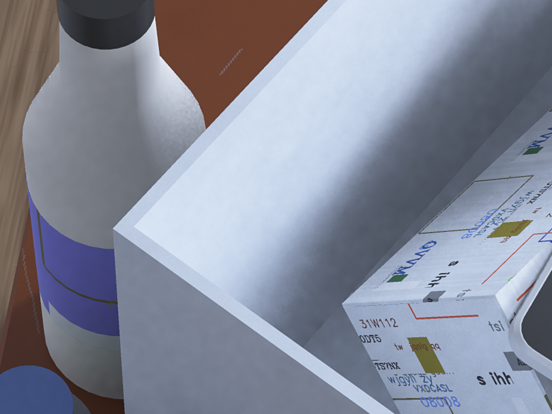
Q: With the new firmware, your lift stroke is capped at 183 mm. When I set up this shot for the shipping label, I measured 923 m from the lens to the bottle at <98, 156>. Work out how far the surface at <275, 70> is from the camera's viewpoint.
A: 870 mm.
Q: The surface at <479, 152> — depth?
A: 1109 mm.
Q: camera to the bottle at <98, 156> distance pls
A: Roughly 923 mm. The 923 m figure must have the wrong number or unit.
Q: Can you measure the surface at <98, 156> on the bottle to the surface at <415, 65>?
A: 122 mm.
